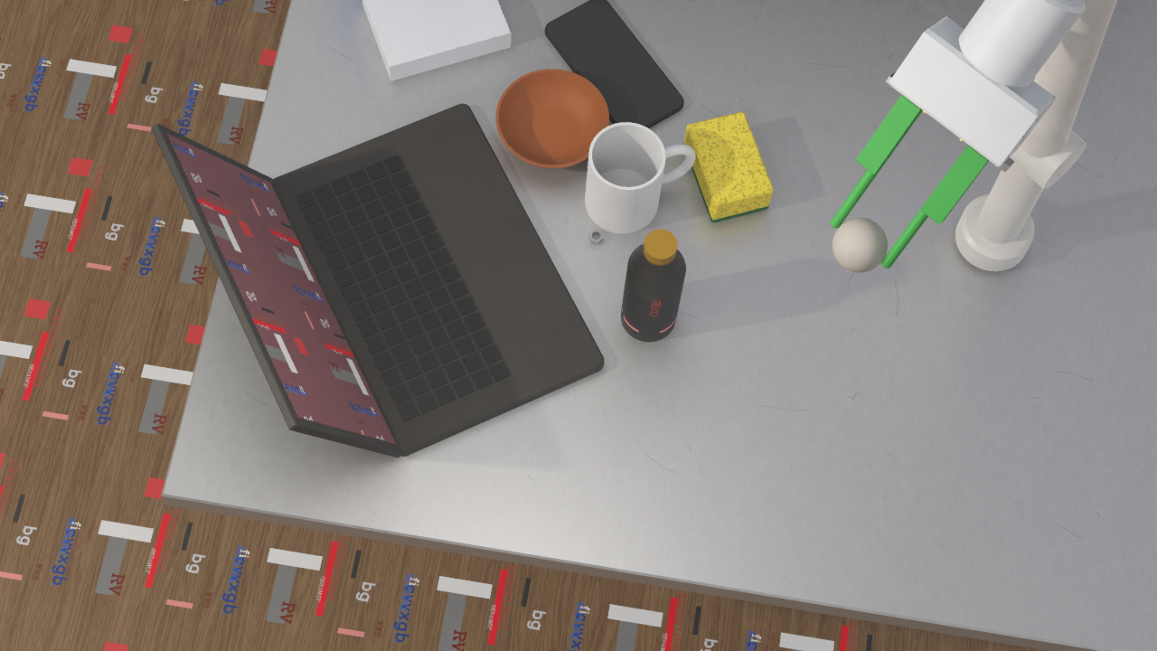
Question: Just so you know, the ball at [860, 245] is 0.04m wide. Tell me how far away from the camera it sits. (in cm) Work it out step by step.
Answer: Physical size ~ 4.0 cm (your figure)
Edge pixels: (832, 245), (887, 245)
Apparent size = 887 - 832 = 55 px
Focal length ~ 1930 px
Distance from the camera = focal length * physical size / apparent size = 1930 * 4.0 / 55 = 140.4 cm
